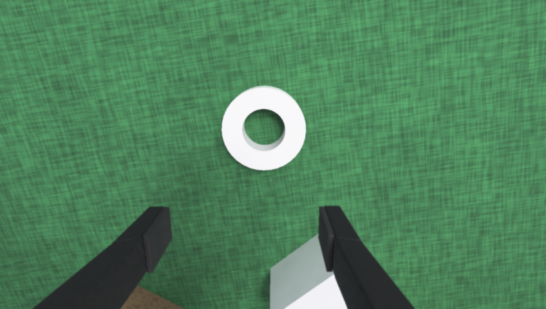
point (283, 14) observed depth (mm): 243
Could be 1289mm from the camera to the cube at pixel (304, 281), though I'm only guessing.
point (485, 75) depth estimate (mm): 255
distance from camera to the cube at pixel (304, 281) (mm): 250
